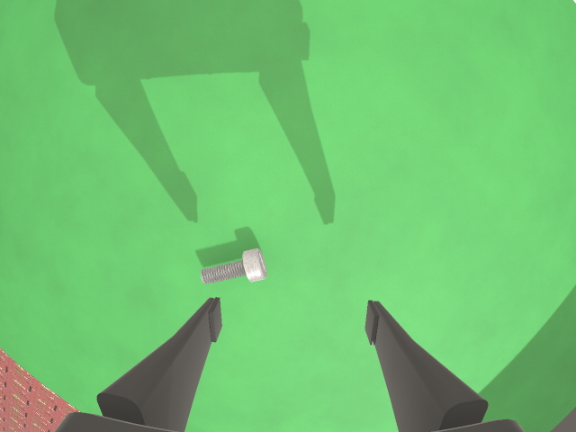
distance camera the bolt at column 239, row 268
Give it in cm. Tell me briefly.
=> Around 19.7 centimeters.
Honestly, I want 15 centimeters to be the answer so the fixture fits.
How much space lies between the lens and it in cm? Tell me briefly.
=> Around 19.7 centimeters.
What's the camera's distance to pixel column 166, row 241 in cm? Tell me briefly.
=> The depth is 20.8 centimeters.
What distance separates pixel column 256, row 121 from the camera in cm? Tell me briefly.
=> Depth: 18.6 centimeters.
